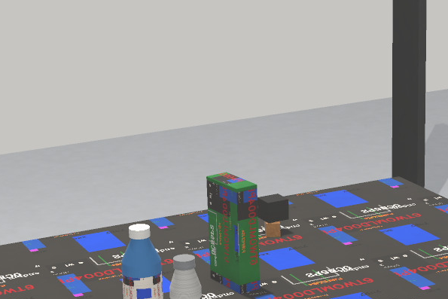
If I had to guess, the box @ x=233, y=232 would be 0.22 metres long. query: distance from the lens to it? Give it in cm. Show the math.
True span ≈ 18.3 cm
Edges: (231, 174), (236, 291)
Span in the image = sqrt((236 - 231)^2 + (291 - 174)^2) = 117 px
Focal length ≈ 1330 px
Distance = focal length * true span / span in the image = 1330 * 18.3 / 117 = 208.0 cm
